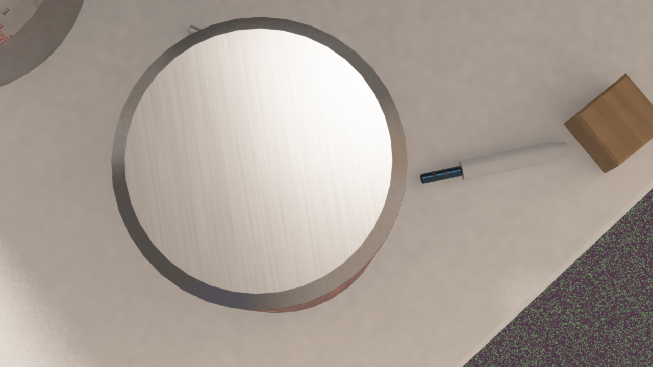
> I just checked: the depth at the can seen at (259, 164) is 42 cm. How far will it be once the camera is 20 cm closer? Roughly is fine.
22 cm.
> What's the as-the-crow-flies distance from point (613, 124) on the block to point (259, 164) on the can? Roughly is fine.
20 cm.
